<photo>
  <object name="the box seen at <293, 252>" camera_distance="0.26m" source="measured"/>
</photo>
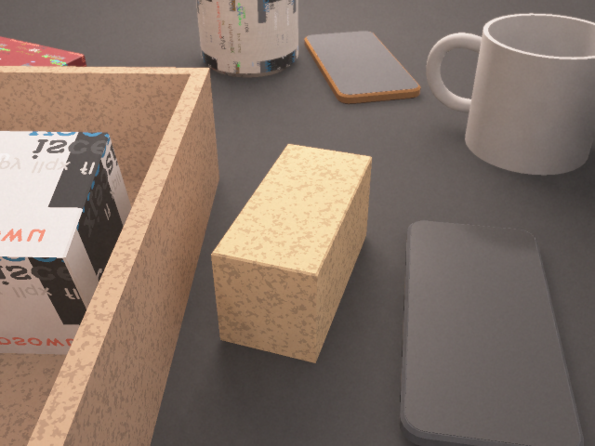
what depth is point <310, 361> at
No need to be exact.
The camera is 0.28m from point <310, 361>.
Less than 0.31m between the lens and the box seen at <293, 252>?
yes
